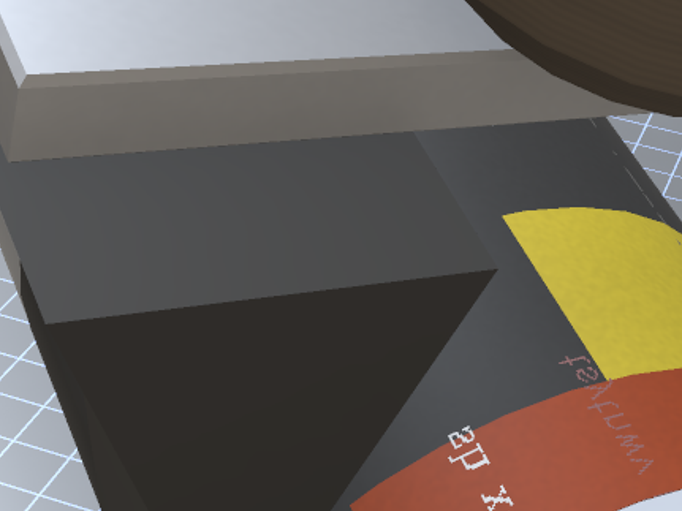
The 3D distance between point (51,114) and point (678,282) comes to 3.1 inches.
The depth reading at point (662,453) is 5.5 inches.
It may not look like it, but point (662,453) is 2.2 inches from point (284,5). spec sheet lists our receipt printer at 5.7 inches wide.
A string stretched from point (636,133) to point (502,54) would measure 27.8 inches.
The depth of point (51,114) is 3.7 inches.
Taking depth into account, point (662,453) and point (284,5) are 2.2 inches apart.
